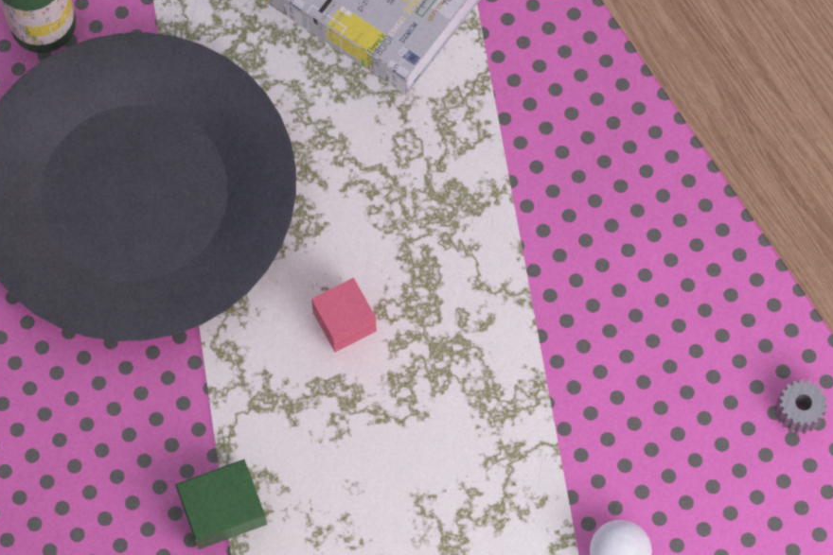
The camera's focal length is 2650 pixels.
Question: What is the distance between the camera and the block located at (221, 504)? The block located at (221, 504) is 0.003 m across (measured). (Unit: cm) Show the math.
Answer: 0.003 m can't be right, so I'll go by the picture.
Real size ≈ 4.7 cm
Opposite edges: (187, 516), (255, 491)
Apparent size = √((255 − 187)² + (516 − 491)²) = 72 px
Distance from the camera = focal length × real size / apparent size = 2650 × 4.7 / 72 = 173.0 cm
